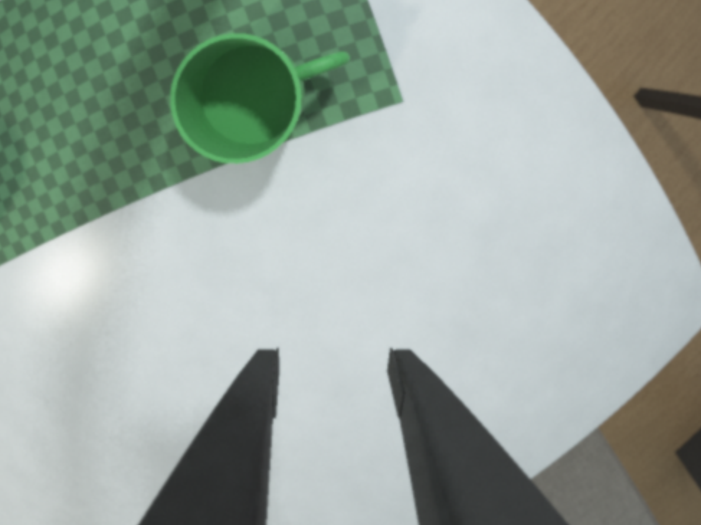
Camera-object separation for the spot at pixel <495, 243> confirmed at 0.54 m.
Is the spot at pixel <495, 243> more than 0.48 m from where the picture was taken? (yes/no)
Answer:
yes
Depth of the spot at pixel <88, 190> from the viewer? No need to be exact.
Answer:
0.48 m
